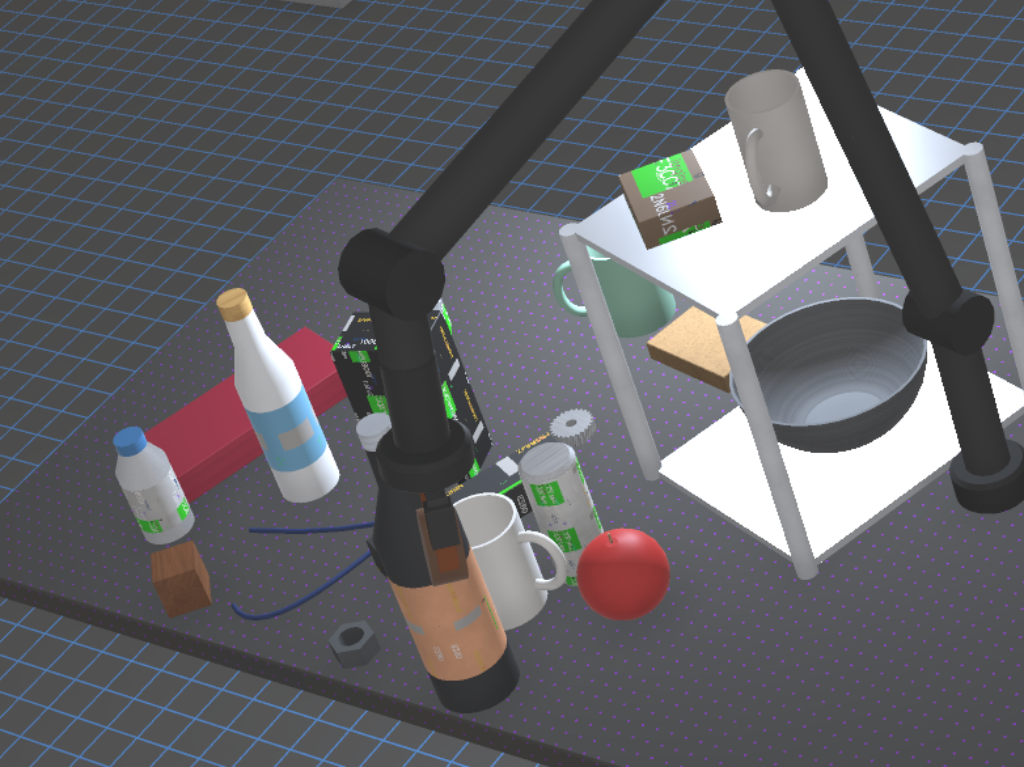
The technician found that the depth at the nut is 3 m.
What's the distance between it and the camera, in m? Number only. 3
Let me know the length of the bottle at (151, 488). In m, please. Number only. 0.12
